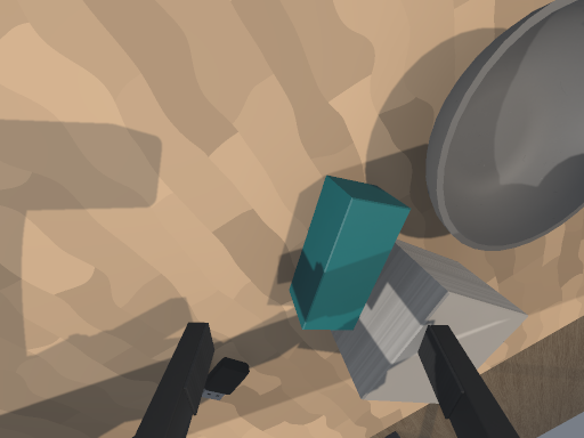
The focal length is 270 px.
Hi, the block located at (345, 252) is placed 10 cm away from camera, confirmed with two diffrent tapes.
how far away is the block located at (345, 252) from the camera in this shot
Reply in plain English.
The camera is separated from the block located at (345, 252) by 10 cm.

